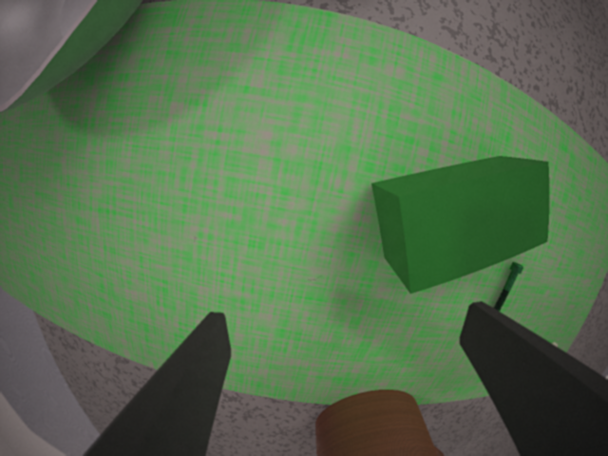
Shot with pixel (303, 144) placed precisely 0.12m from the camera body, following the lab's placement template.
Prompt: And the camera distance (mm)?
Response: 120 millimeters.

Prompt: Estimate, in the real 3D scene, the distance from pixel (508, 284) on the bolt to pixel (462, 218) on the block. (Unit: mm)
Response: 96 millimeters.

